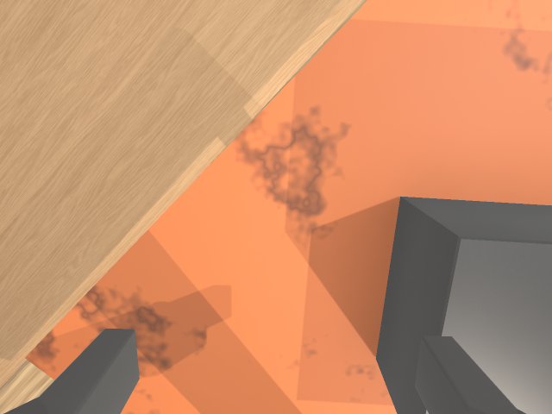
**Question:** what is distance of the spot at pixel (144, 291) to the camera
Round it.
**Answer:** about 21 centimetres

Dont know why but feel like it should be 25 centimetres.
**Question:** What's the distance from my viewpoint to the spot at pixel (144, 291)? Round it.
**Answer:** about 21 centimetres

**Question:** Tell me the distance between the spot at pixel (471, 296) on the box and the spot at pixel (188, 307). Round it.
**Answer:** about 15 centimetres

